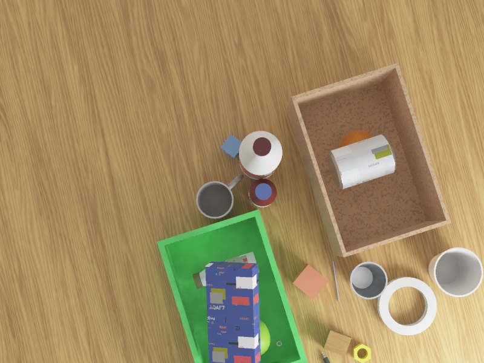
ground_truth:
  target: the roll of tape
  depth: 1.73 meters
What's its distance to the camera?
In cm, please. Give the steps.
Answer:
Depth = 173.0 cm (your figure)
There's nothing to calculate: the depth is 173.0 cm.
